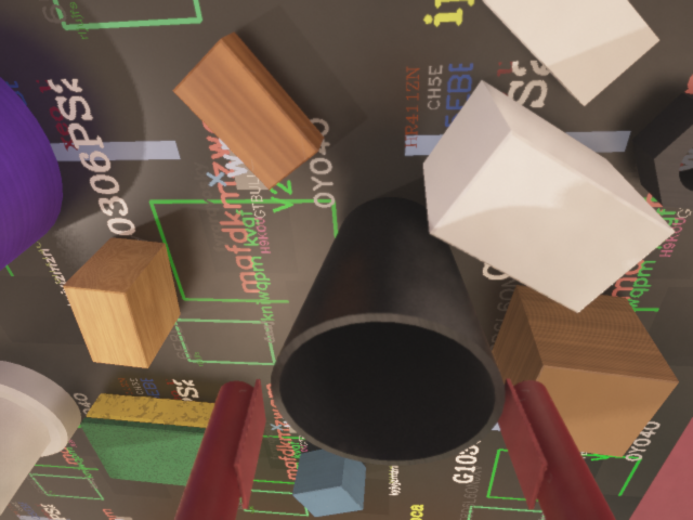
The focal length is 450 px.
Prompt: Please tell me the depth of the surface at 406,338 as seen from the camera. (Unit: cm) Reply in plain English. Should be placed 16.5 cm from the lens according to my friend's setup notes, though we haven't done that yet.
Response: In camera coordinates, the surface at 406,338 has a depth of 20.8 cm.

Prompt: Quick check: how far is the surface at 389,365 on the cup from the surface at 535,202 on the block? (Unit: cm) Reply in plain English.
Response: In the real scene, the surface at 389,365 on the cup and the surface at 535,202 on the block are separated by 9.7 cm, point to point.

